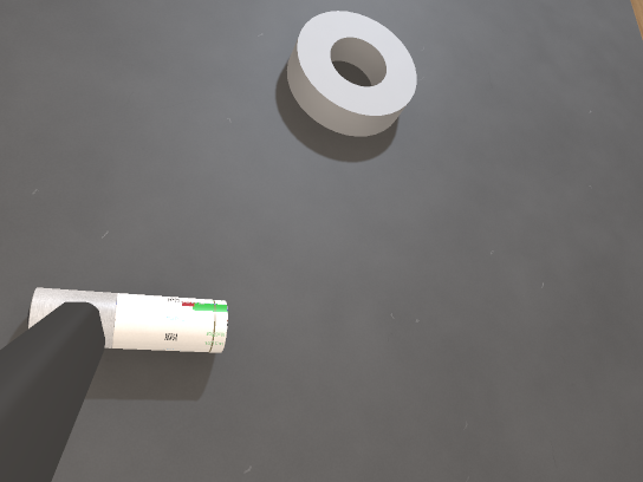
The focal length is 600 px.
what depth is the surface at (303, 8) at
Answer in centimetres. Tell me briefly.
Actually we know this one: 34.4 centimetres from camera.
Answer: That's given as 34.4 centimetres.
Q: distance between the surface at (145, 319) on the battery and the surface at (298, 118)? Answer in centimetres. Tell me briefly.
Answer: I get 13.9 centimetres.
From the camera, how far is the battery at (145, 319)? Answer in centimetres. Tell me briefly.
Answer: 22.2 centimetres from the camera.
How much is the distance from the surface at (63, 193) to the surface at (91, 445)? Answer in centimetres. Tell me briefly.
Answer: I get 10.5 centimetres.
